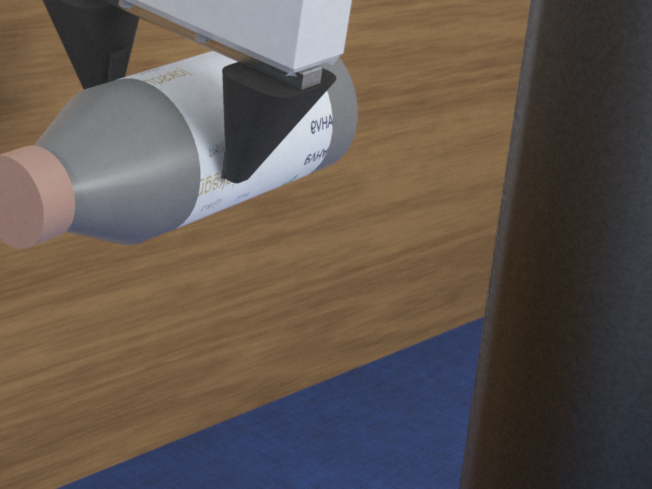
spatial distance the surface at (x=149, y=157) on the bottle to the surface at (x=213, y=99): 0.037 m.
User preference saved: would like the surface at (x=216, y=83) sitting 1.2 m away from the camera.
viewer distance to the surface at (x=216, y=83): 0.548 m.
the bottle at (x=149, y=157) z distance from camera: 0.517 m.
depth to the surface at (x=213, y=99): 0.542 m.
